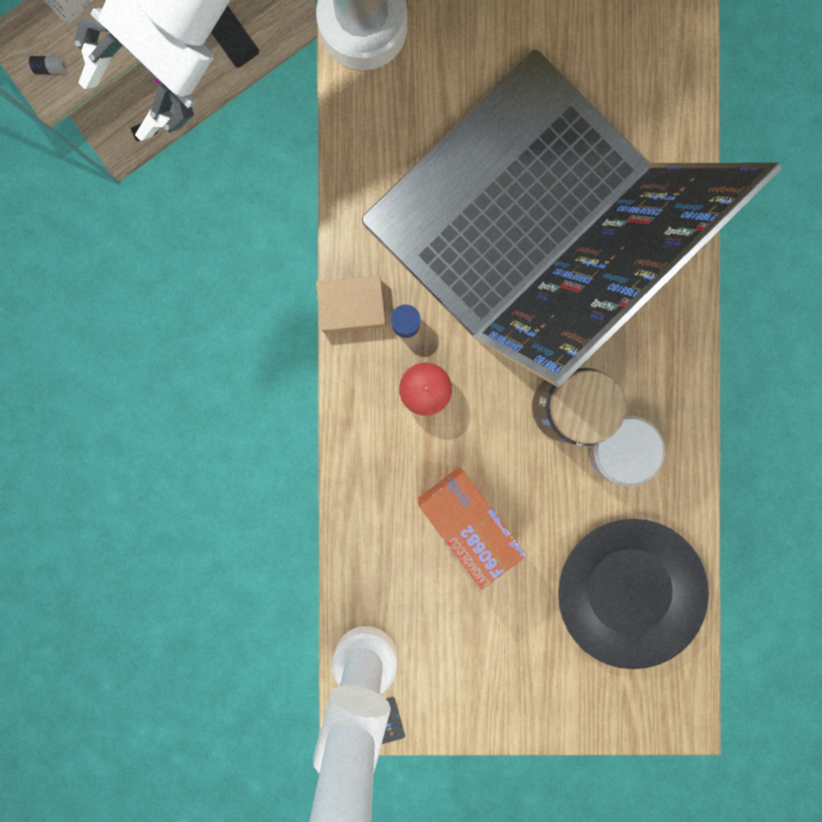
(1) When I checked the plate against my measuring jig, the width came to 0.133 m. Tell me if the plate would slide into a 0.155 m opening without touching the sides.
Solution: Yes.
